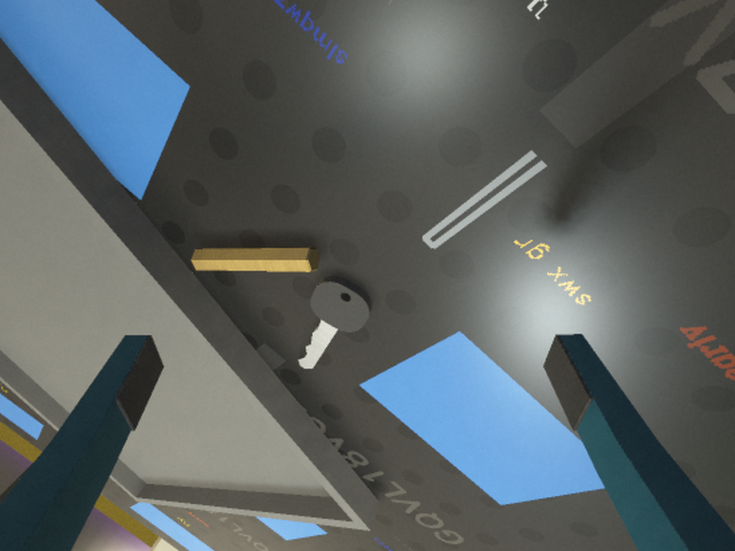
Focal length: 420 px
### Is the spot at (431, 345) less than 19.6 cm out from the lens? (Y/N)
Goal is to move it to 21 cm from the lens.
Y

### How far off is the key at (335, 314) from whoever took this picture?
15.3 cm

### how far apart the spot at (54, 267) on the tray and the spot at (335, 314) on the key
15.3 cm

